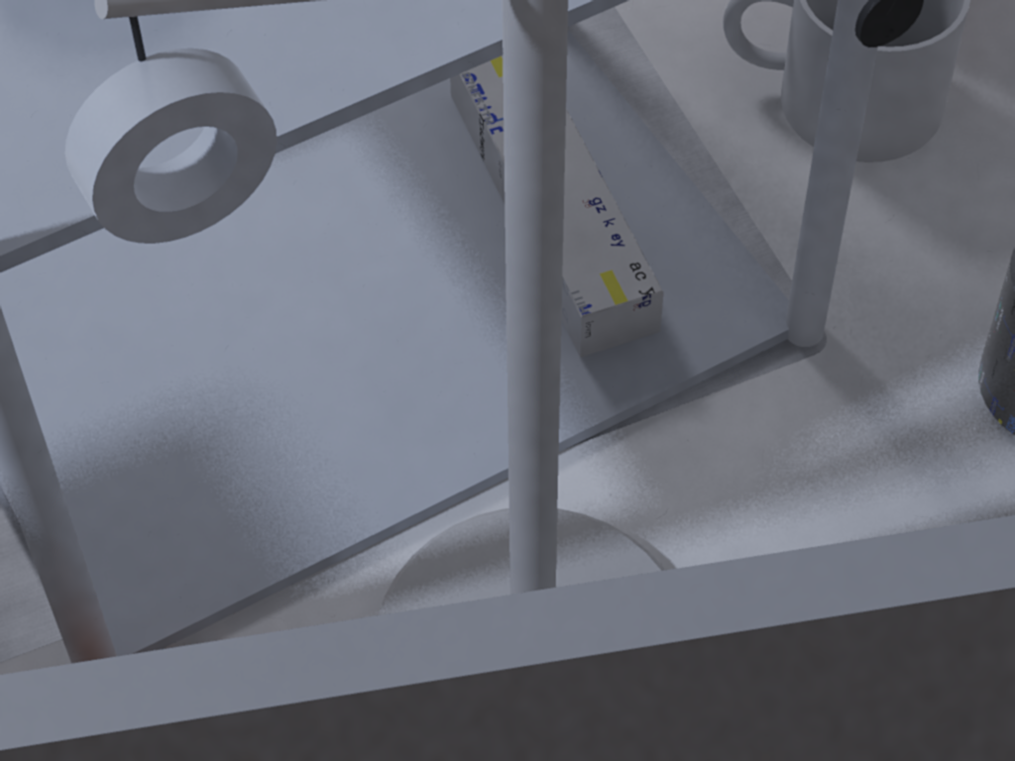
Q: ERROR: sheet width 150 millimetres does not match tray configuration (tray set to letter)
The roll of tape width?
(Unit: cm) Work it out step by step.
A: Depth: about 61.3 cm
Edges: (87, 200), (253, 90)
Apparent size = sqrt((253 - 87)^2 + (200 - 90)^2) = 199 px
Focal length: about 2200 px
True size = depth * apparent size / focal length = 61.3 * 199 / 2200 = 5.5 cm
